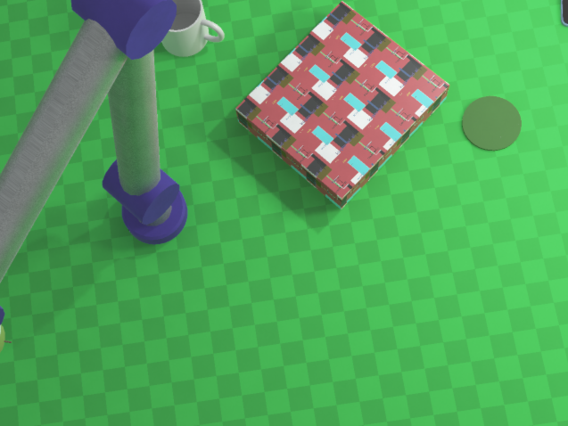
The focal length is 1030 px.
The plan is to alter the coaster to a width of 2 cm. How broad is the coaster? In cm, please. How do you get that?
Depth ≈ 164.1 cm
Edges: (462, 123), (521, 123)
Apparent size = 521 − 462 = 59 px
Real size = depth × apparent size / focal length = 164.1 × 59 / 1030 = 9.4 cm
